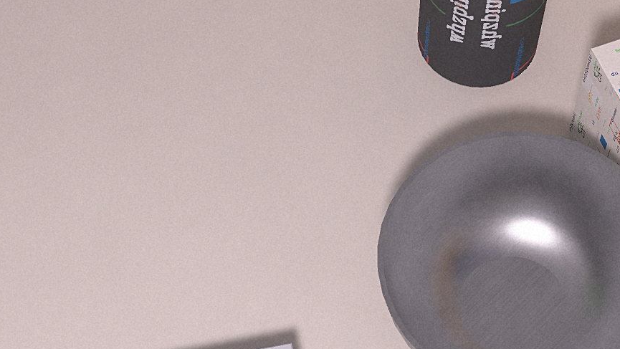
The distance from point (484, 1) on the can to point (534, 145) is 8 centimeters.
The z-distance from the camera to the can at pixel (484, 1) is 75 centimeters.
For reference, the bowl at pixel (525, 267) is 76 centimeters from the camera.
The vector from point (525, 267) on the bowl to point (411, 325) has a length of 8 centimeters.
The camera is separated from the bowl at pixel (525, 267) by 76 centimeters.
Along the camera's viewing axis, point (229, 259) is 77 centimeters out.
